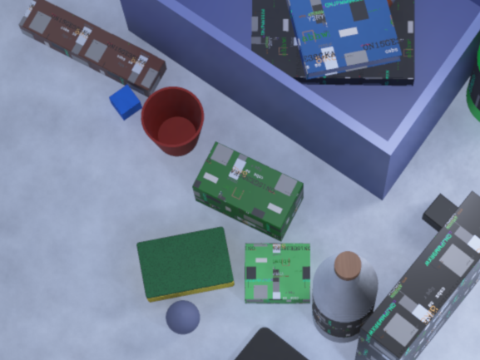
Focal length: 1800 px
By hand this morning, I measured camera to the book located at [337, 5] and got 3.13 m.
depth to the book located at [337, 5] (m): 3.13
